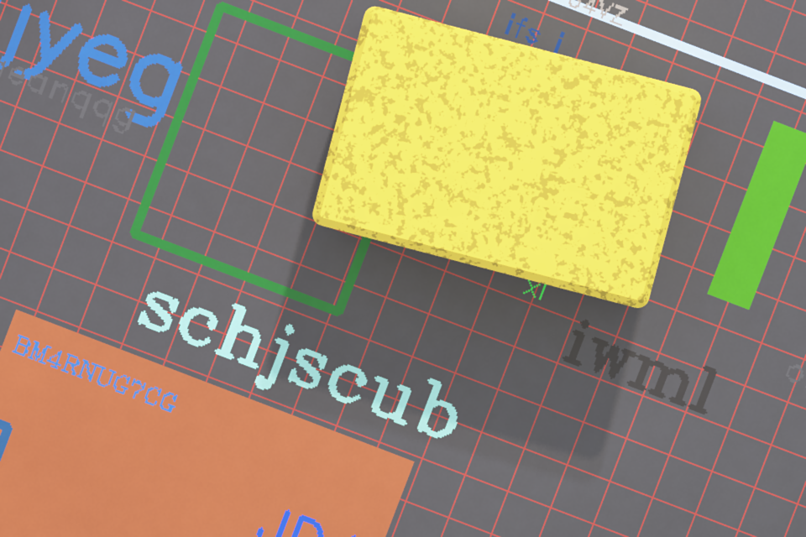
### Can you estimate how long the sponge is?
86 mm

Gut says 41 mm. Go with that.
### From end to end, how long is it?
86 mm

